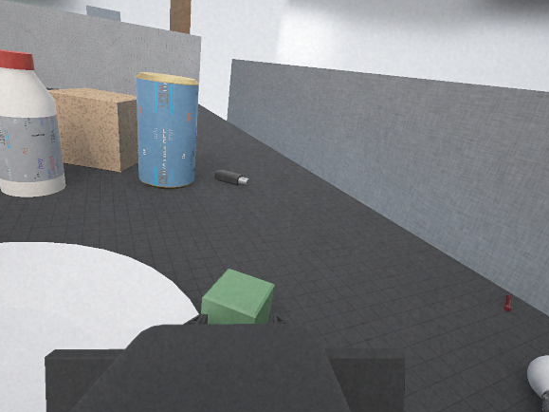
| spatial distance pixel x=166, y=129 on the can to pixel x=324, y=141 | 44.4 centimetres. |
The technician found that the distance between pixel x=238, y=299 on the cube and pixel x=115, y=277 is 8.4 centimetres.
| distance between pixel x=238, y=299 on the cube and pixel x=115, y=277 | 8.4 centimetres. |
